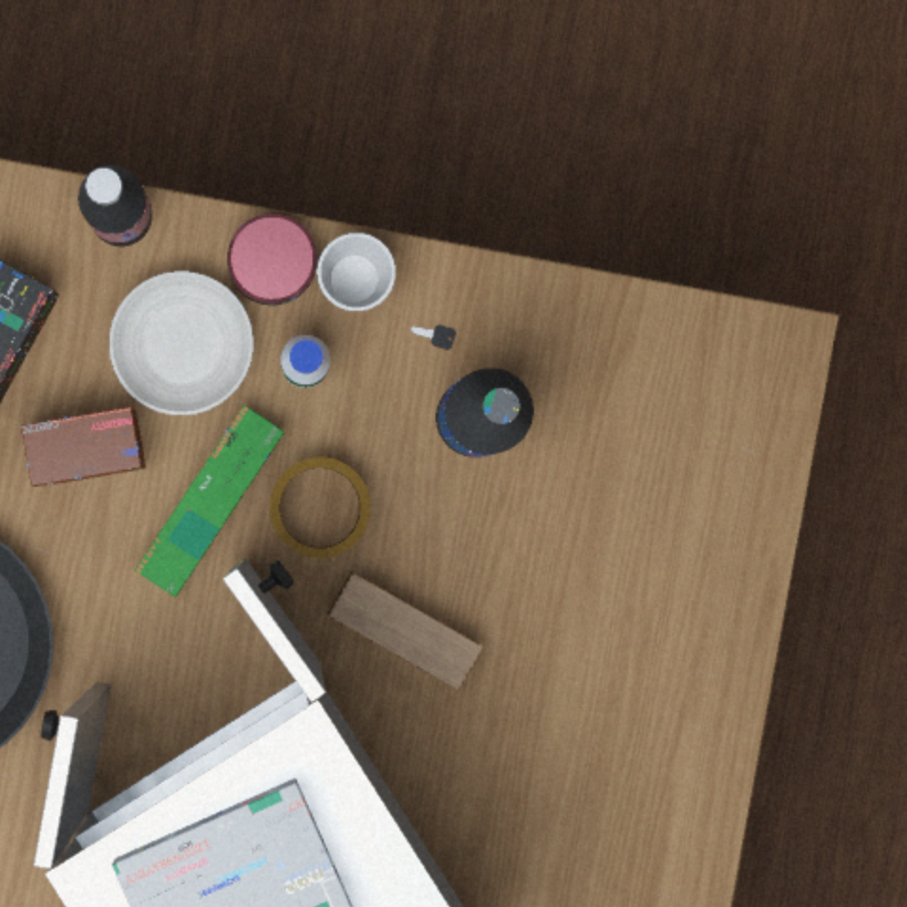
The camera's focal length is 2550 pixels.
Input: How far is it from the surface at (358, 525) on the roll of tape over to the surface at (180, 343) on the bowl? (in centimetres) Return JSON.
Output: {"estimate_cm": 25}
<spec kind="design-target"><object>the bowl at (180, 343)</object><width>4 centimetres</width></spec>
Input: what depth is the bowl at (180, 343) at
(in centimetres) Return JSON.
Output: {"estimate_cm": 243}
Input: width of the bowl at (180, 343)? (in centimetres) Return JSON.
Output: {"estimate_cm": 13}
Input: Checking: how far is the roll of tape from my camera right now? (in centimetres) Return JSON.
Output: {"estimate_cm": 239}
